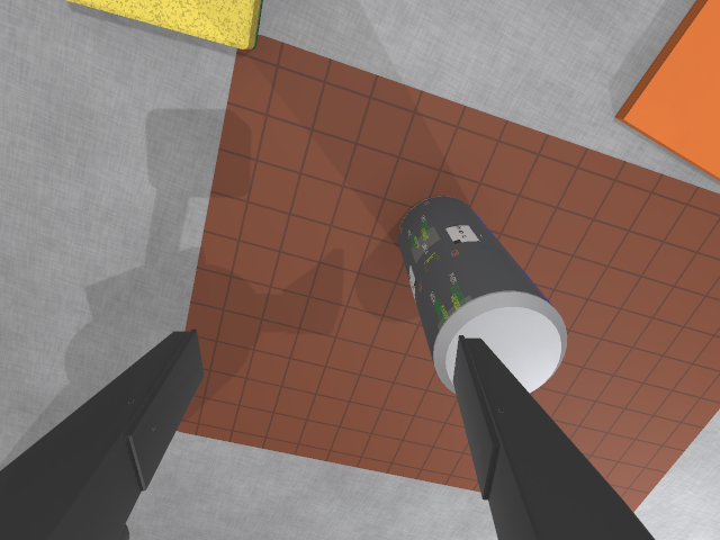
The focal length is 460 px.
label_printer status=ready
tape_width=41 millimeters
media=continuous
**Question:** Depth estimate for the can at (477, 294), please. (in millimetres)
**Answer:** 172 millimeters.

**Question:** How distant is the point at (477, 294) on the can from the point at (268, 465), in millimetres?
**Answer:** 287 millimeters.

